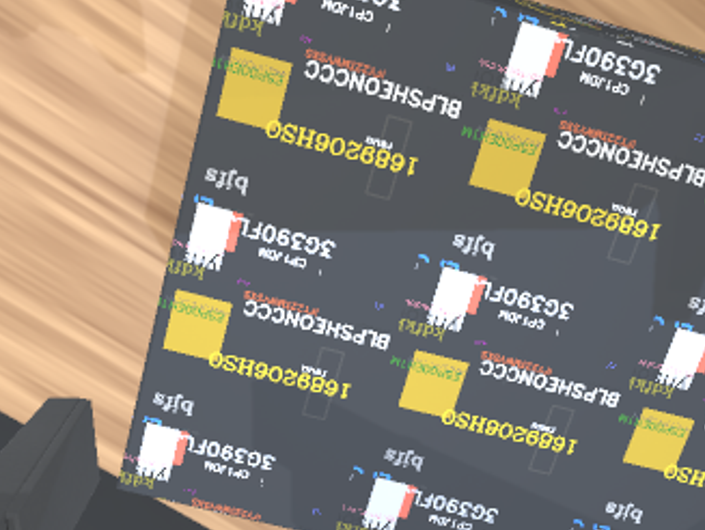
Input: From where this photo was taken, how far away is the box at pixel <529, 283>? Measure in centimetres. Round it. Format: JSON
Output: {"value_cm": 18}
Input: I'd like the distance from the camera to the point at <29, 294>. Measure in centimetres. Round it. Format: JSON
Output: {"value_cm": 30}
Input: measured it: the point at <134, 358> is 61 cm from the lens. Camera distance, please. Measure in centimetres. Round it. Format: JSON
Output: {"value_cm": 61}
